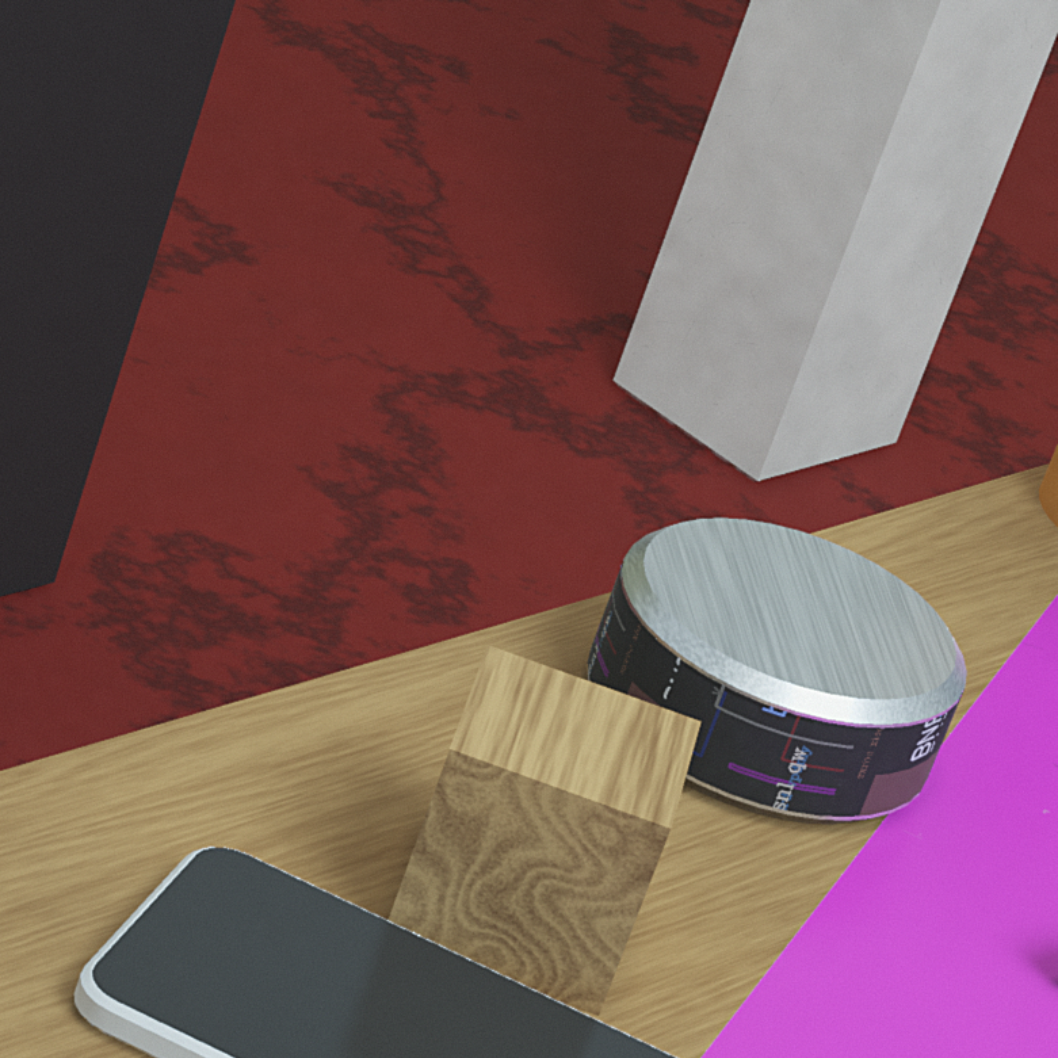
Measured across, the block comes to 49 mm.
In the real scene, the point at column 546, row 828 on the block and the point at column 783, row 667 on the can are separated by 121 mm, point to point.
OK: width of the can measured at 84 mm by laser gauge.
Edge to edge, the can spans 84 mm.
